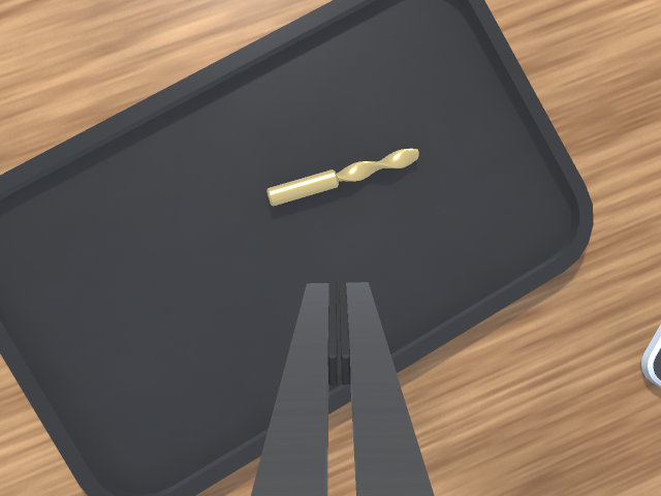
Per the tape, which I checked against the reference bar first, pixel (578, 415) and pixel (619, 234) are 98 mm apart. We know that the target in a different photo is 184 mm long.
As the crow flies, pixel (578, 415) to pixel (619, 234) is 98 mm.
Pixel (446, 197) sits 285 mm from the camera.
